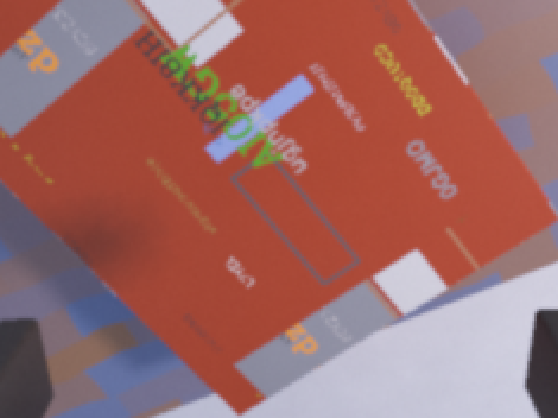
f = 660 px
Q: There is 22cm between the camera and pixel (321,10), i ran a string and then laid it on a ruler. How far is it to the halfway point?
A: 11cm
